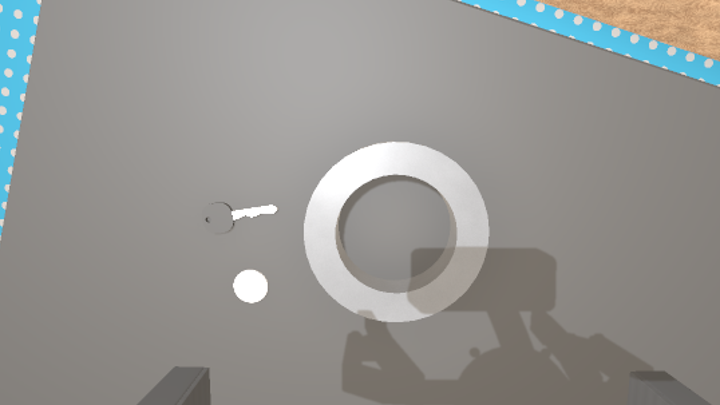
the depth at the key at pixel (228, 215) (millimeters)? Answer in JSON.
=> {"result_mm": 285}
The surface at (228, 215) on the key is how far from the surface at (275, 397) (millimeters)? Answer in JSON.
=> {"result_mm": 139}
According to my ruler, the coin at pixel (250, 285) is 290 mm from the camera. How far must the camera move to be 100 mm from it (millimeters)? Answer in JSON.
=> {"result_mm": 190}
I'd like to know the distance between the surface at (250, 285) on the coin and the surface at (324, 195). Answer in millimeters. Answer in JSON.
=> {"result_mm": 88}
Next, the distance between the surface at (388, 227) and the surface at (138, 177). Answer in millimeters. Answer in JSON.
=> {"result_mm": 170}
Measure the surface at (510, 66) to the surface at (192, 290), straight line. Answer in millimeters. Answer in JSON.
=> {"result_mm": 260}
